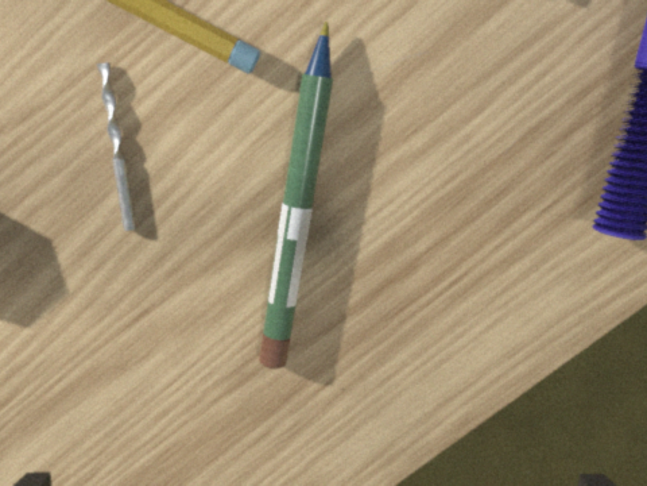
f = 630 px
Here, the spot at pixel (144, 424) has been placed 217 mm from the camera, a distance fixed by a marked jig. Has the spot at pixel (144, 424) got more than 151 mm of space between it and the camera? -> Yep
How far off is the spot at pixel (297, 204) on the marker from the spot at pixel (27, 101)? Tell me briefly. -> 86 mm
